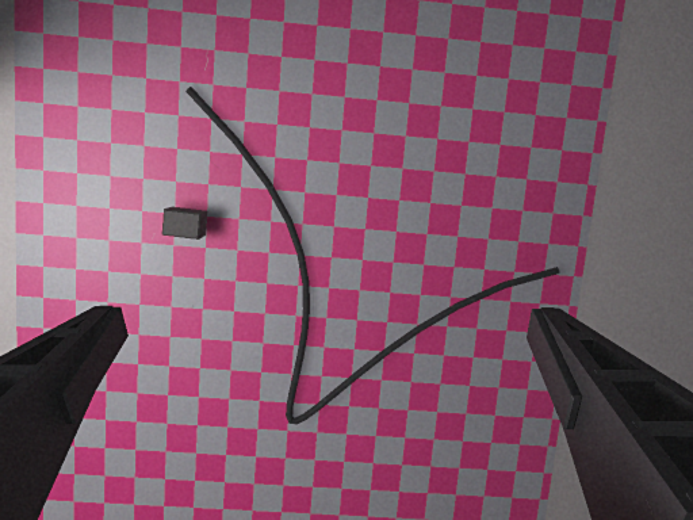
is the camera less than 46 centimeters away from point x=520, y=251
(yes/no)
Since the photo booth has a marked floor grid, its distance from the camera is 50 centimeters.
No.
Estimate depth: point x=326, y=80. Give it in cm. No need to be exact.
47
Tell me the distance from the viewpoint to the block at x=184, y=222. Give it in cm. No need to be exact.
45
